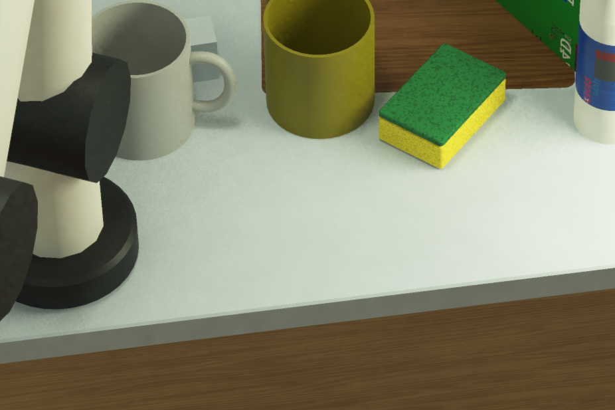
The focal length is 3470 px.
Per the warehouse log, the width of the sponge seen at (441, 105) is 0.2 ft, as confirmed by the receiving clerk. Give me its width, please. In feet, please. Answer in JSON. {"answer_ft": 0.2}
